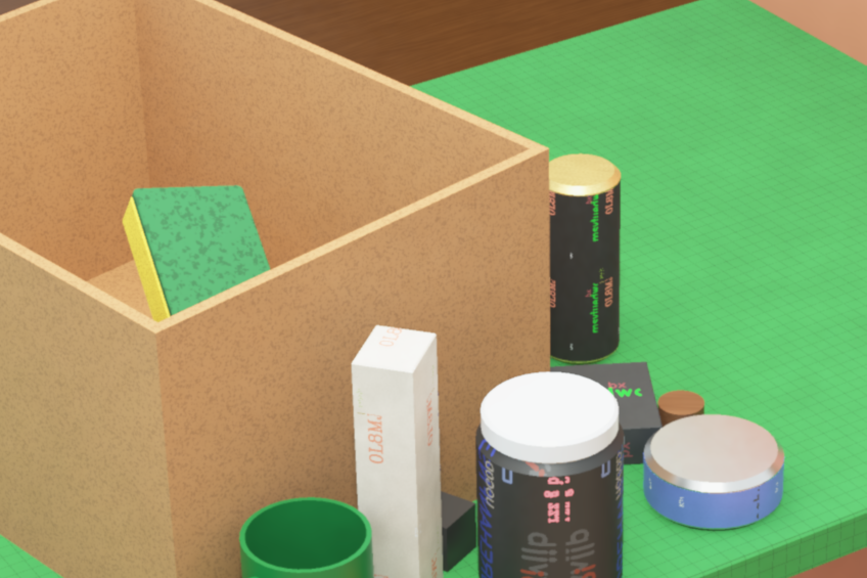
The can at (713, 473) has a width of 8 centimeters.
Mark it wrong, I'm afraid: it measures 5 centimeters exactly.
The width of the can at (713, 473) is 5 centimeters.
